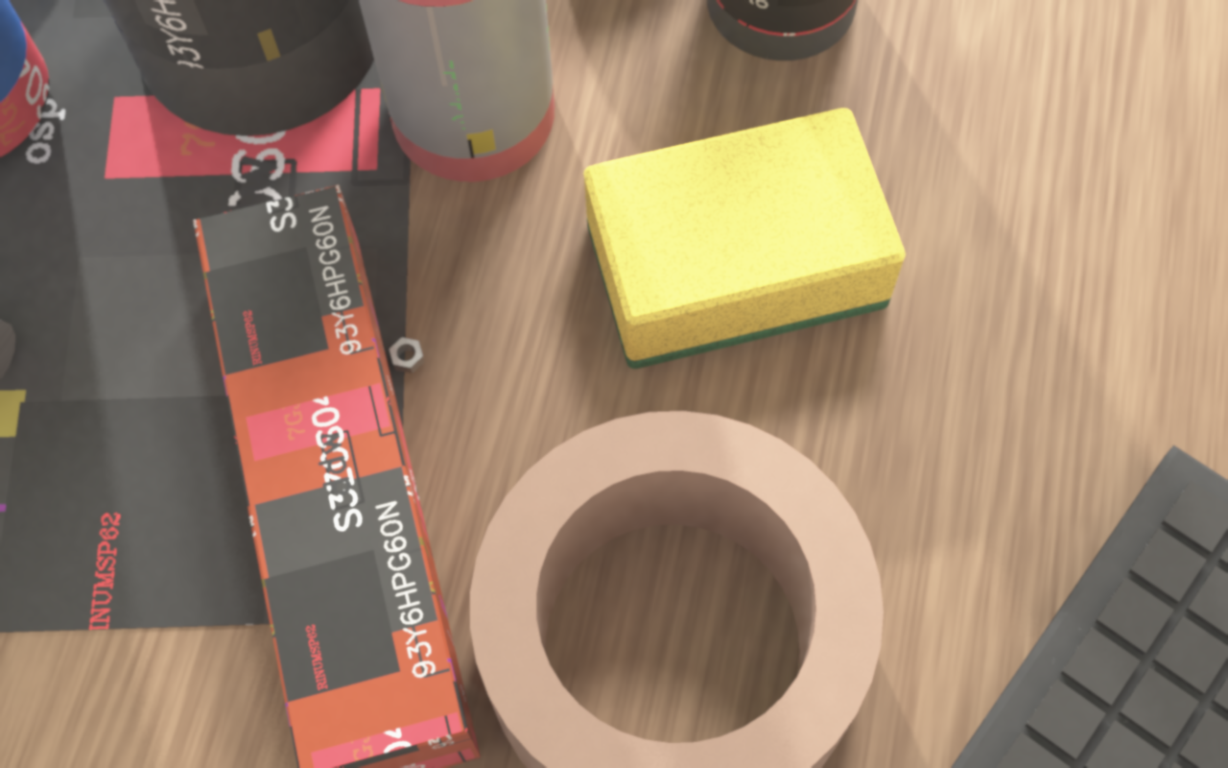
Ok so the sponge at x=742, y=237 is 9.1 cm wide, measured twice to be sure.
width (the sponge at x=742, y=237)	9.1 cm
